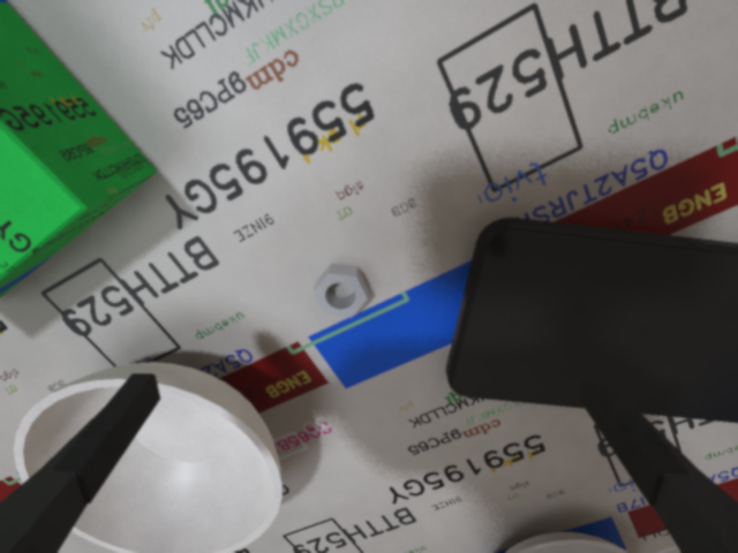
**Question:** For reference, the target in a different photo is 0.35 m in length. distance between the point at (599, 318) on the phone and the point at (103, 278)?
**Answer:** about 0.175 m

